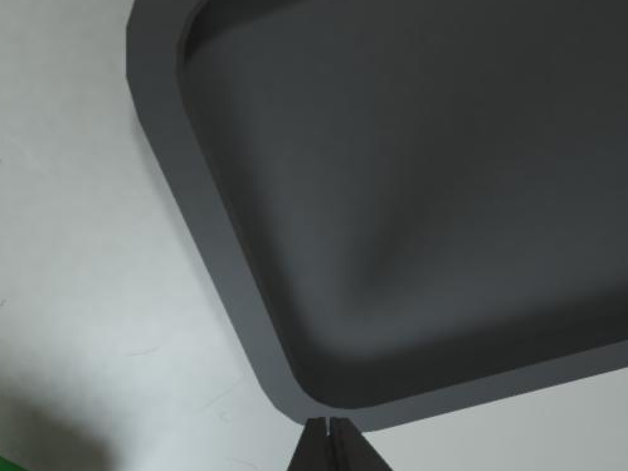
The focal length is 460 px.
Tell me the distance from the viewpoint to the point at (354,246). 100 mm
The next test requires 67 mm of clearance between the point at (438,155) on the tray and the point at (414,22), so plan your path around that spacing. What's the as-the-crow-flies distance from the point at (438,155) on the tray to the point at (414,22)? 24 mm
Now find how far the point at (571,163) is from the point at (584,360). 43 mm
